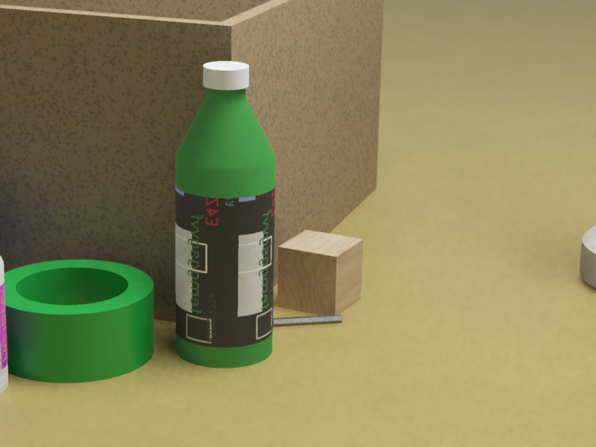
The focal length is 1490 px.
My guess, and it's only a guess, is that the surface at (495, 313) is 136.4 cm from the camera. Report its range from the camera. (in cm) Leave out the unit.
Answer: 111.7
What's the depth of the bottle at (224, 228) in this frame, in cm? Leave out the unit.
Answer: 97.6
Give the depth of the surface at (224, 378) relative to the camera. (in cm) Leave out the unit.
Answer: 98.9
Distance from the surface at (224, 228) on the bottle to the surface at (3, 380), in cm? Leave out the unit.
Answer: 17.3
